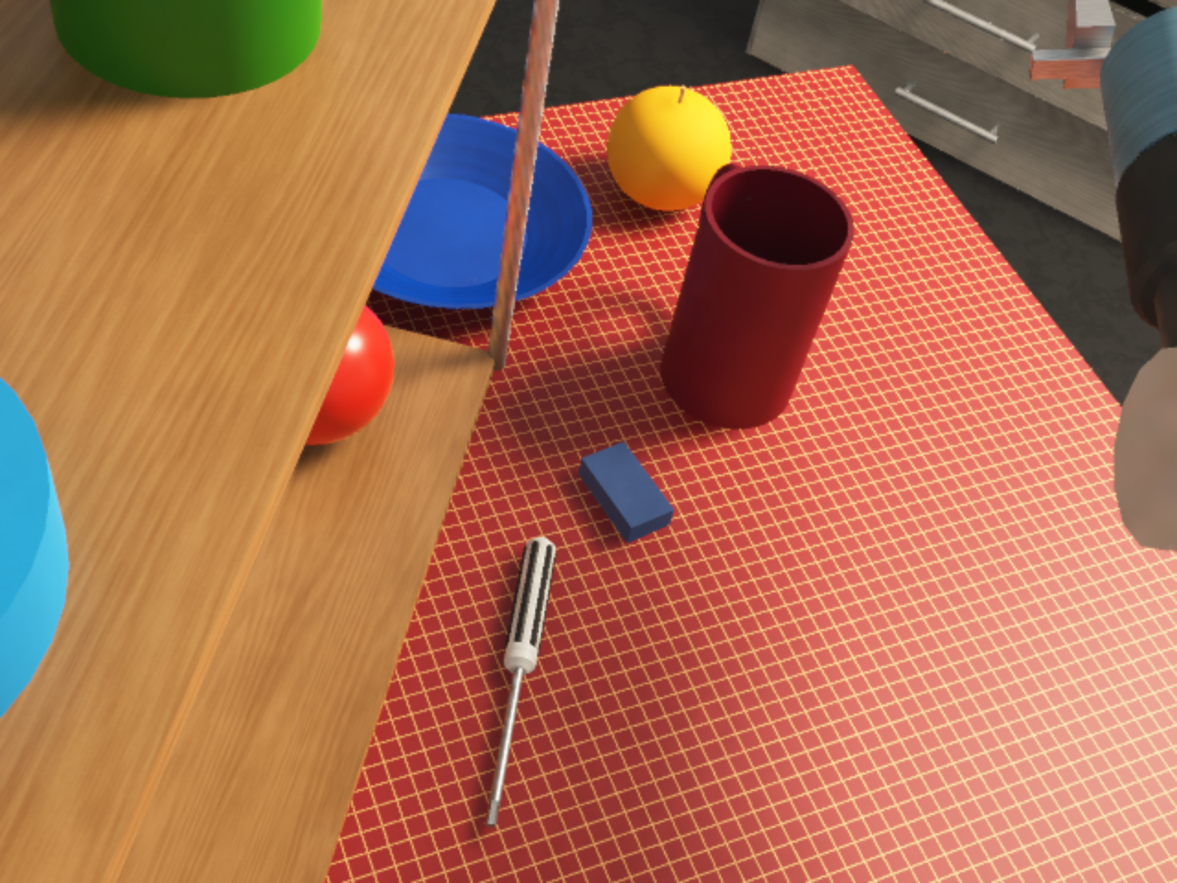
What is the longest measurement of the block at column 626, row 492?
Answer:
close to 4.7 centimeters
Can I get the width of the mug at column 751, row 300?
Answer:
I'd estimate 6.8 centimeters.
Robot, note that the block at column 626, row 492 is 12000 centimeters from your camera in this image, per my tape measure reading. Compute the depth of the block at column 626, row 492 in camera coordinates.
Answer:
12000 centimeters can't be right. It looks like about 65.5 centimeters.
